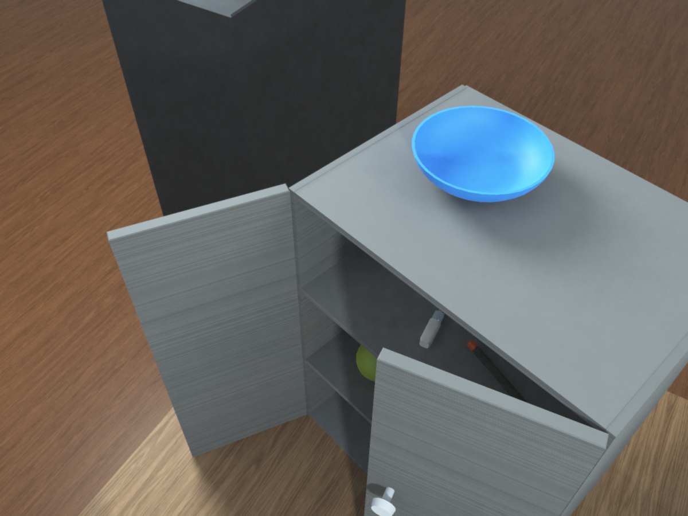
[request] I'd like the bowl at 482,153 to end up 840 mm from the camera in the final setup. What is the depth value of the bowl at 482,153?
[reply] 729 mm
